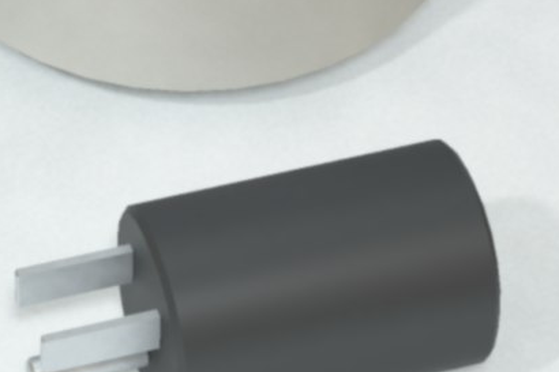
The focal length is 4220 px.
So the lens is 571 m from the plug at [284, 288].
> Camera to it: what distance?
Roughly 571 millimetres. The 571 m figure must have the wrong number or unit.
